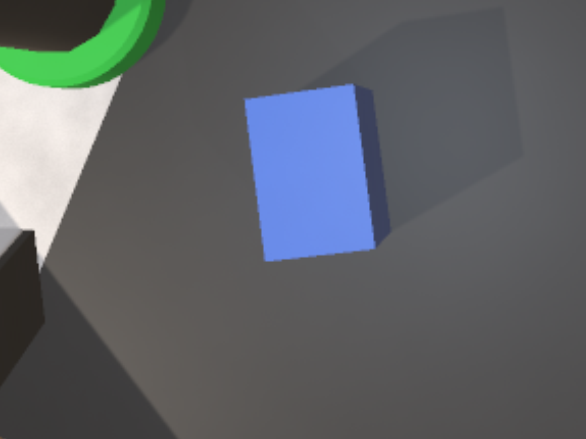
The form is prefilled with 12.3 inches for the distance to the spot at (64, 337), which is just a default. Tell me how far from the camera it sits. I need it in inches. Approx. 17.2 inches
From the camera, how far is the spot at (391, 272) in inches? Approx. 15.8 inches
